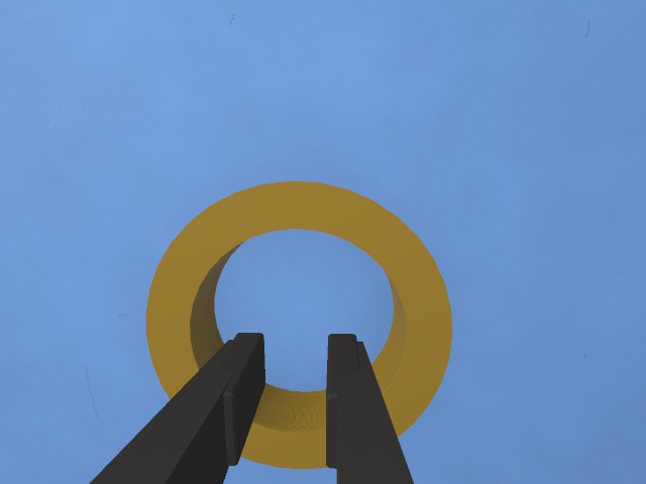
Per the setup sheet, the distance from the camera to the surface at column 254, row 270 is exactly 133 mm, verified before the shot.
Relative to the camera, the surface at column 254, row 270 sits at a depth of 133 mm.
